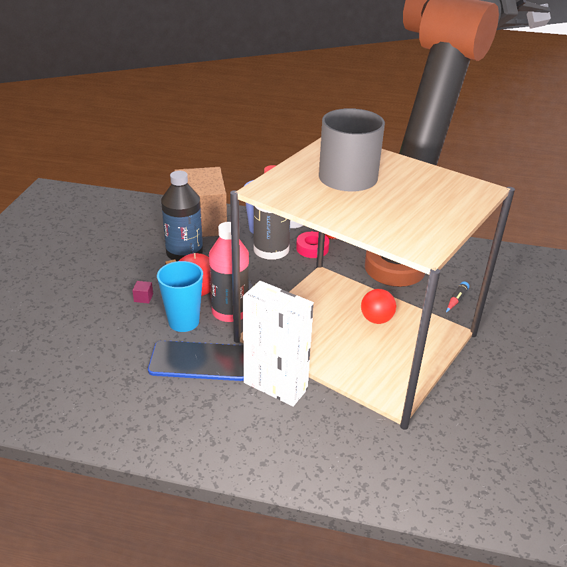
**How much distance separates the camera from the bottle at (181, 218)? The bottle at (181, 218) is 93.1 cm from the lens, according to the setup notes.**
93.1 cm.

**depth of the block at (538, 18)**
About 102.7 cm.

